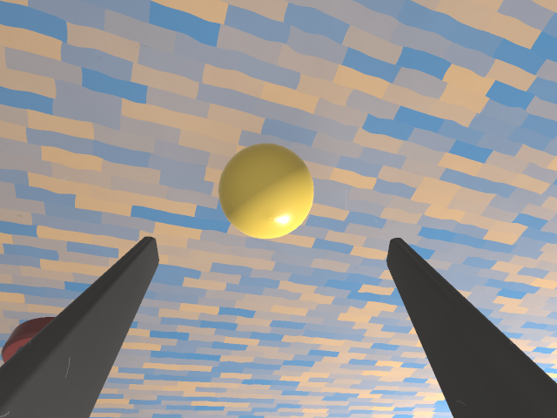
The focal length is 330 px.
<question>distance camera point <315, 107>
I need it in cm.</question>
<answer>The camera is 23.6 cm from point <315, 107>.</answer>
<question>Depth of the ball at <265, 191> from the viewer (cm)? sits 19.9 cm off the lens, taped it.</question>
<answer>19.9 cm, as you mentioned.</answer>
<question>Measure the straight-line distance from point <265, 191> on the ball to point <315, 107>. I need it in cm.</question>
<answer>8.1 cm</answer>
